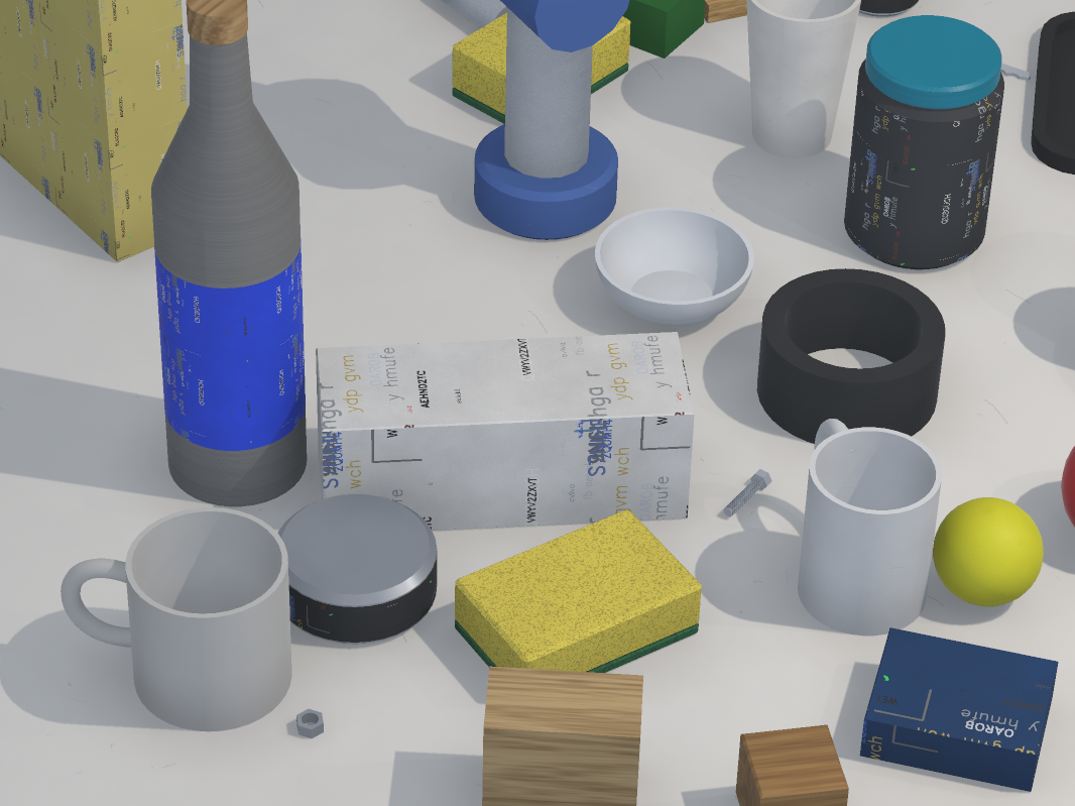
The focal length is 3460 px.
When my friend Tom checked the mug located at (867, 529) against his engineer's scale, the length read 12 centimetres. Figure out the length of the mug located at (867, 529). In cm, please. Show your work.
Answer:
True size ≈ 12.0 cm (given)
So the length is 12.0 cm.
